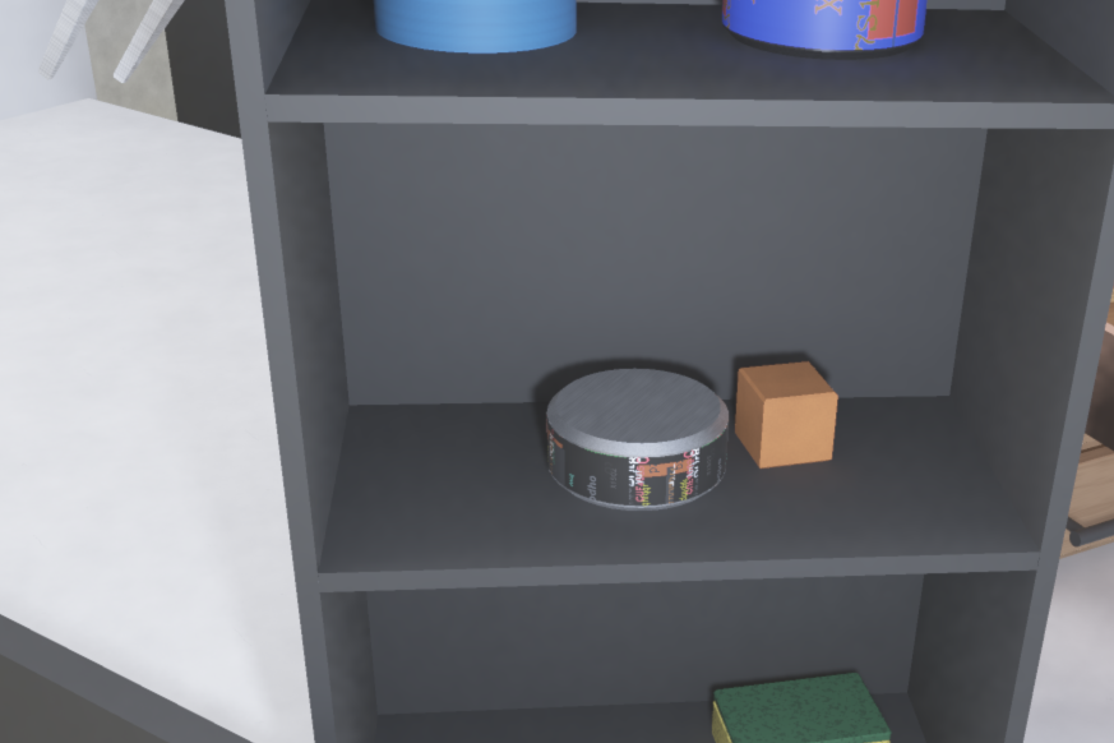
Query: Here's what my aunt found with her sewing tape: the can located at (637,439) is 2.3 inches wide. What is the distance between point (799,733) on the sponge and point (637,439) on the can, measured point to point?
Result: Taking depth into account, point (799,733) on the sponge and point (637,439) on the can are 6.4 inches apart.
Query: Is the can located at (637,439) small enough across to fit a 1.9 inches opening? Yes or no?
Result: No.
